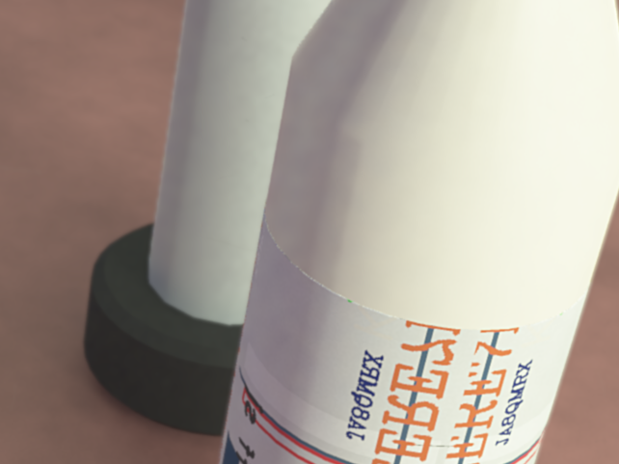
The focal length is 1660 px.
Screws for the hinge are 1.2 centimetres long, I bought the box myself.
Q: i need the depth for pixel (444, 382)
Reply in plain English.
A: The camera is separated from pixel (444, 382) by 35.4 centimetres.
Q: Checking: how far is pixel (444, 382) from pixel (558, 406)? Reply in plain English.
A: Going straight from pixel (444, 382) to pixel (558, 406) covers 24.7 centimetres.
